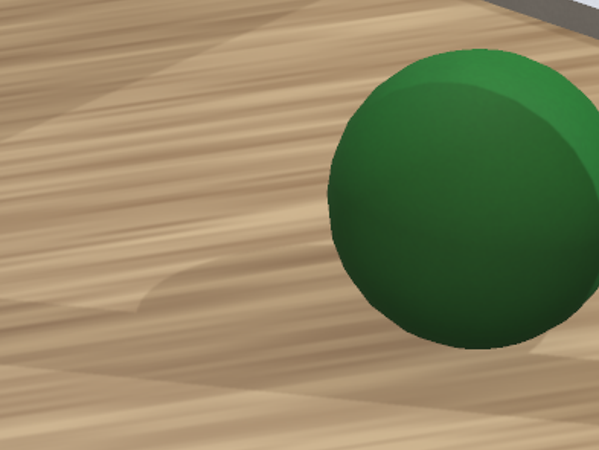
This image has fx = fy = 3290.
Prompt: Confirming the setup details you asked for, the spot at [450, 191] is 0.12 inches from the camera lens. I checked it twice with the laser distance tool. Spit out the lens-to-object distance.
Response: 0.12 inches can't be right. It looks like about 17.7 inches.

